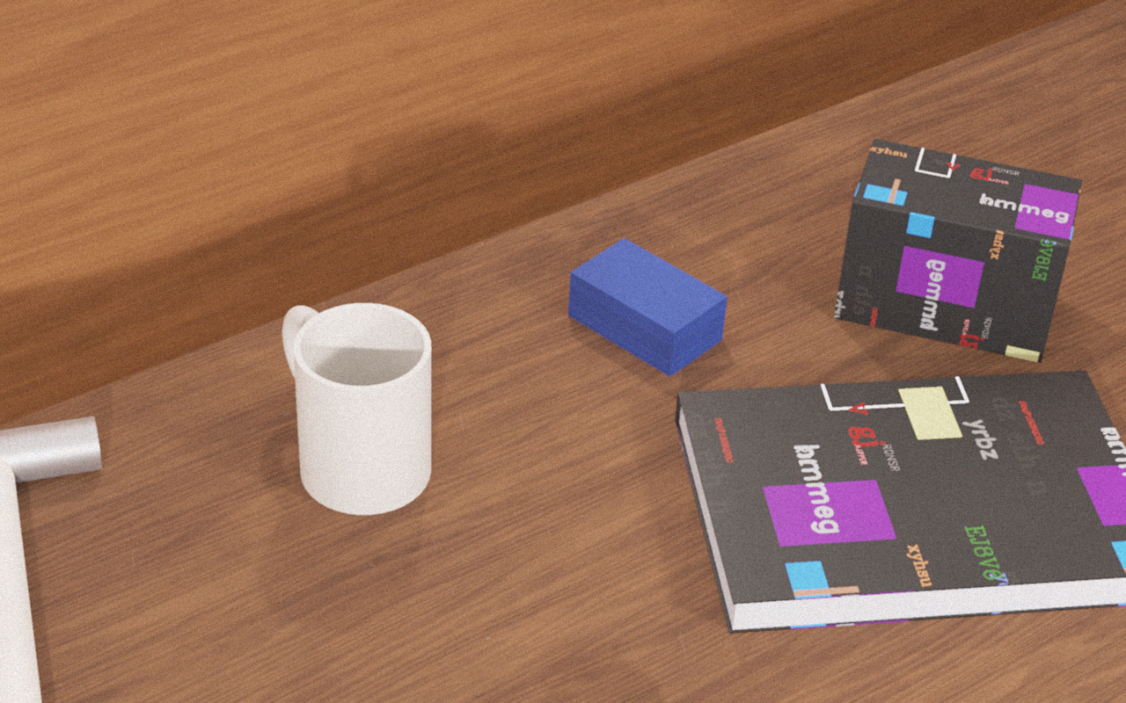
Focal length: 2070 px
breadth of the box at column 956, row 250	0.115 meters.
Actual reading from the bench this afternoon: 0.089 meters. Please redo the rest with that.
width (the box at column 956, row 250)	0.089 meters.
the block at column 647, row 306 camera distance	0.862 meters.
